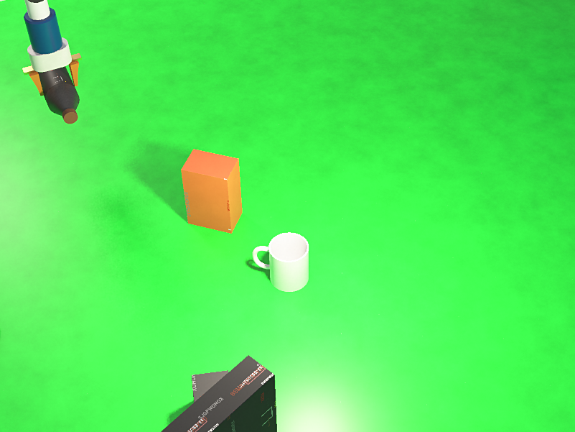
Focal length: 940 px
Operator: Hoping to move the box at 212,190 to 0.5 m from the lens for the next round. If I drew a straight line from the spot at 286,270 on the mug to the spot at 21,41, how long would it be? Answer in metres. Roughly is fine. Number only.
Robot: 1.1
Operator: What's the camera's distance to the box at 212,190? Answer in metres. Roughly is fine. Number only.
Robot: 1.9
